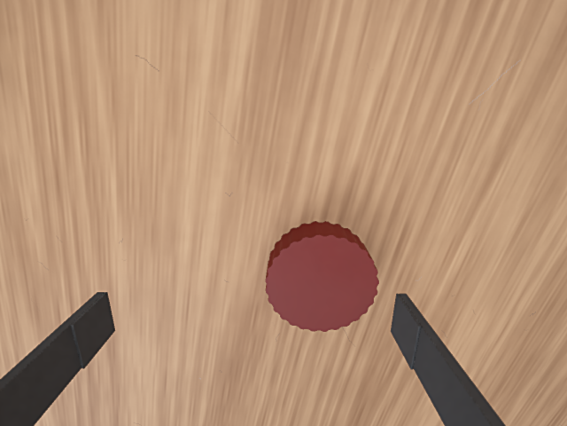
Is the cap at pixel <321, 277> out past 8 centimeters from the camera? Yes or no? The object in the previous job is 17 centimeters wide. Yes.
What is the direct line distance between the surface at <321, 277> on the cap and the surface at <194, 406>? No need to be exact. Roughly 14 centimeters.
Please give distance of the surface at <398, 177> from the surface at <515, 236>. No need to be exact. Roughly 7 centimeters.
